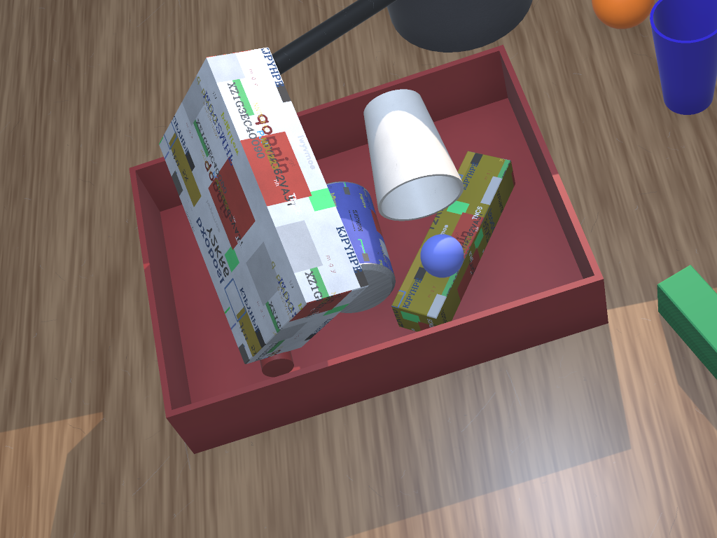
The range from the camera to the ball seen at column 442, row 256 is 109.6 cm.
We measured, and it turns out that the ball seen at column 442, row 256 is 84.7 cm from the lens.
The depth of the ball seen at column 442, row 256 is 84.7 cm.
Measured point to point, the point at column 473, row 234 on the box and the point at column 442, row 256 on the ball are 4.9 cm apart.
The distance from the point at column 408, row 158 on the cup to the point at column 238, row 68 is 14 cm.
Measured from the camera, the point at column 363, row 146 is 99.5 cm away.
